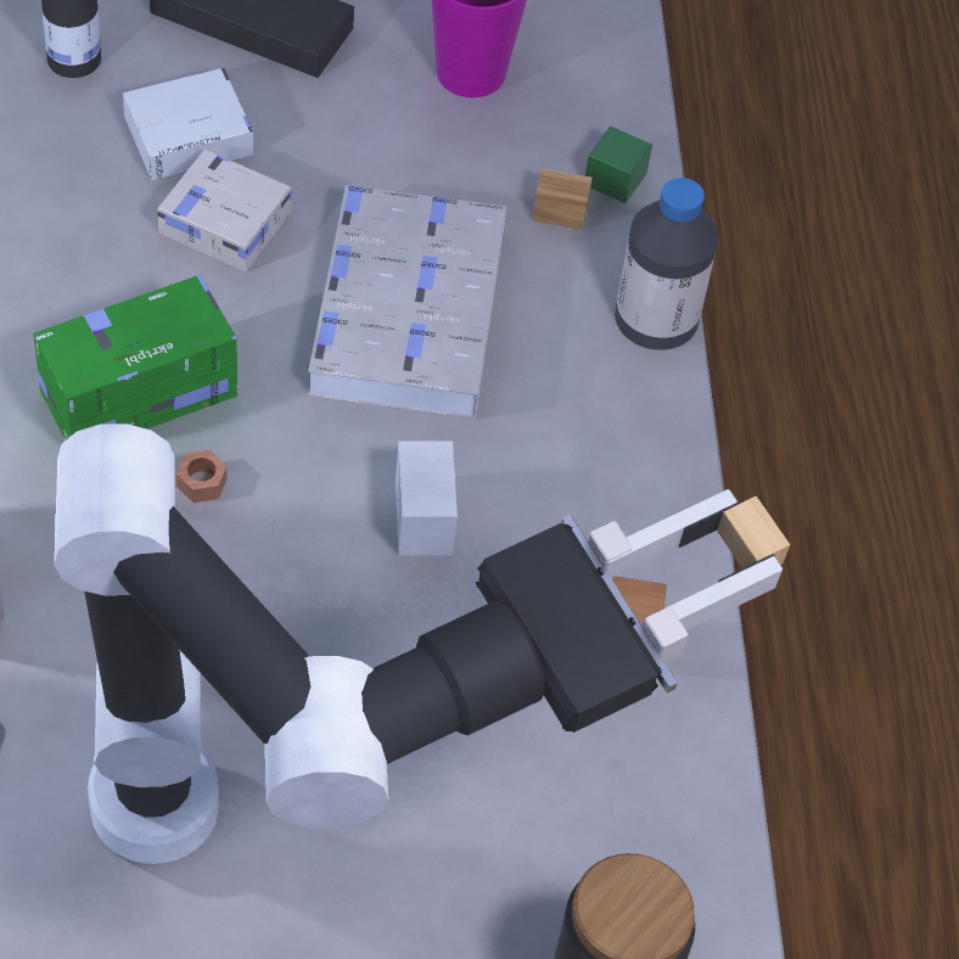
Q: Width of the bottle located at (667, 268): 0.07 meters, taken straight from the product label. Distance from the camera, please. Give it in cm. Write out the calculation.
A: Actual span ~ 7.0 cm (as stated)
Edge pixels: (626, 254), (710, 273)
Apparent span = sqrt((710 - 626)**2 + (273 - 254)**2) = 86 px
Focal length ~ 2500 px
Distance = focal length * actual span / apparent span = 2500 * 7.0 / 86 = 203.5 cm
